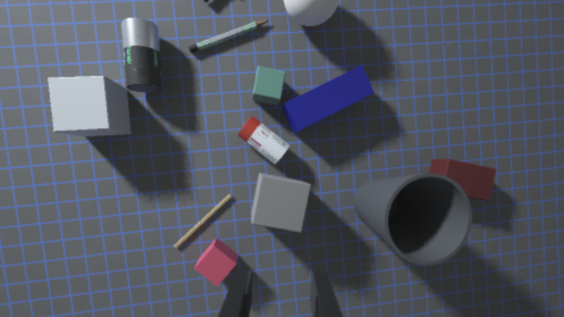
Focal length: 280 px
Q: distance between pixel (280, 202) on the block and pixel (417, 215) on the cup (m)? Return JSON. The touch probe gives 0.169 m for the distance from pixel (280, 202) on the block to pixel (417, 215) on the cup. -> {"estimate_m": 0.169}
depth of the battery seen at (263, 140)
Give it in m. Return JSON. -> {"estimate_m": 0.328}
